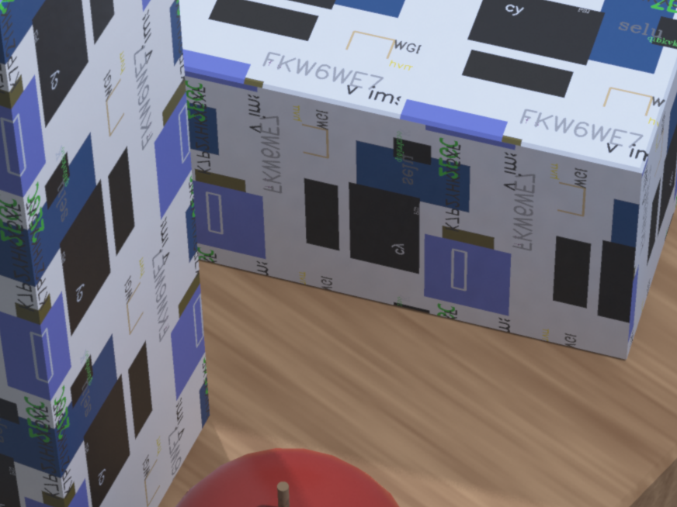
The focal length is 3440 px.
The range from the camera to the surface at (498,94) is 81 centimetres.
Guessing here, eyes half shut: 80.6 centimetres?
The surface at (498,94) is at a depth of 81 centimetres.
